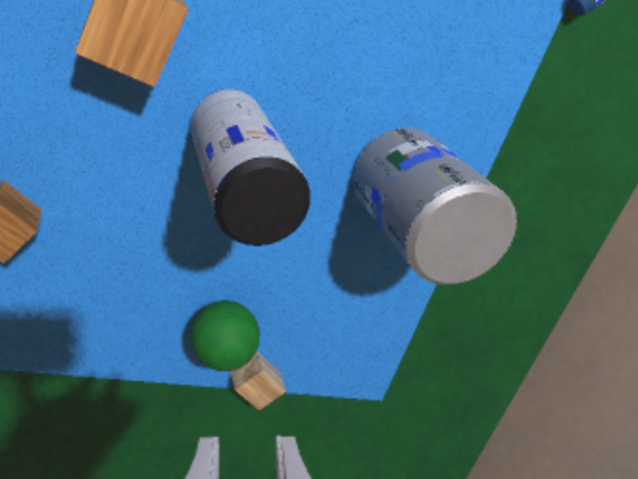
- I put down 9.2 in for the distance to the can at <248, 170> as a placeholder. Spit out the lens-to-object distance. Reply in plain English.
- Close to 12 in.
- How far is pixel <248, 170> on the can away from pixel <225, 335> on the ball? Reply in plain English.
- ~7.6 in
